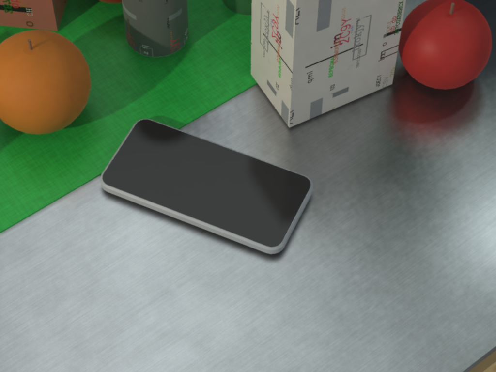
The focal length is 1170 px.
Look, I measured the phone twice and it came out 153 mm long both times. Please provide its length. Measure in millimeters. The span of the phone along its longest direction is 153 mm.
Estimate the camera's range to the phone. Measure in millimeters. The z-distance from the camera to the phone is 891 mm.
